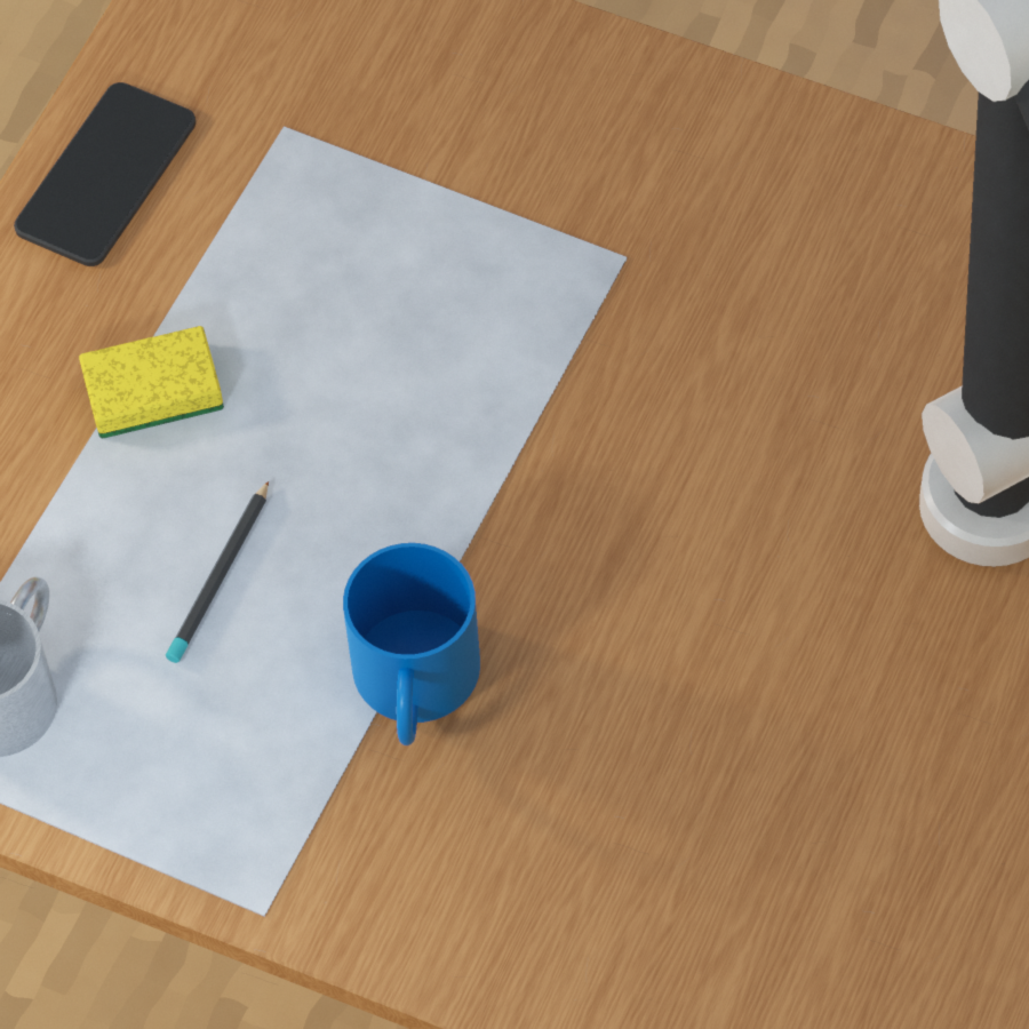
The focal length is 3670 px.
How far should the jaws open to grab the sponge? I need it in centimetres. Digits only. 6
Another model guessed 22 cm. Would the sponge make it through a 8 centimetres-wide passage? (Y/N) Y
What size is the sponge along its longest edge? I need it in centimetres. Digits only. 9
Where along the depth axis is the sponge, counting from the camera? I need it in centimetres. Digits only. 251
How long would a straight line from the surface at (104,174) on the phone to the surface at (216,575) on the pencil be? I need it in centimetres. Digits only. 34
